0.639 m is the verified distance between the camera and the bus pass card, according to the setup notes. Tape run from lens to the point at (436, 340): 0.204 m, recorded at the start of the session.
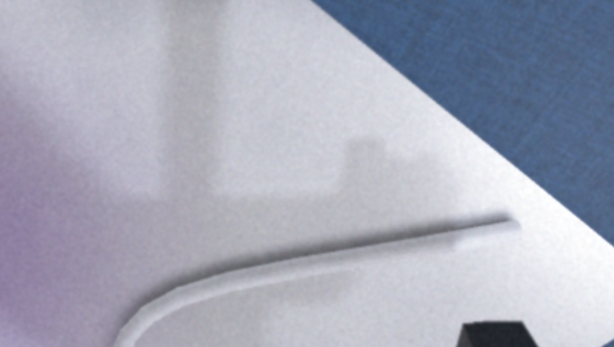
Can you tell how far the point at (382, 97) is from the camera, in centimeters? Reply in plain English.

It's 15.8 centimeters away.

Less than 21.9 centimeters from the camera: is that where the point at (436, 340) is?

yes

